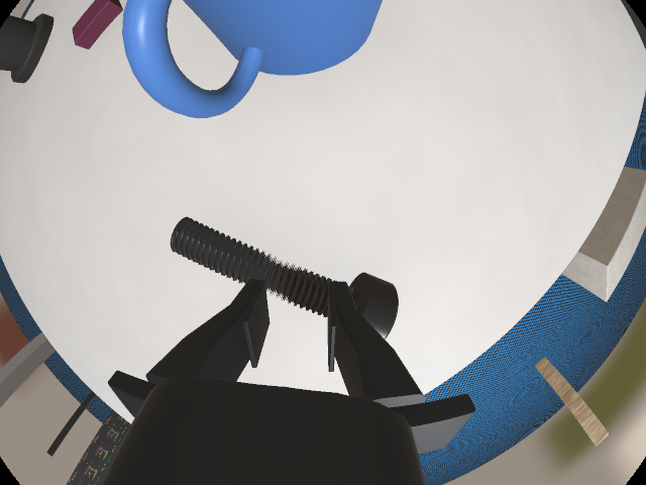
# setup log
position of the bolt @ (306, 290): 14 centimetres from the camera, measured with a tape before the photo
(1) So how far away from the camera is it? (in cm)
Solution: 14 centimetres
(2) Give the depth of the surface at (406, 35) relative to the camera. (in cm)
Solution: approximately 11.8 centimetres
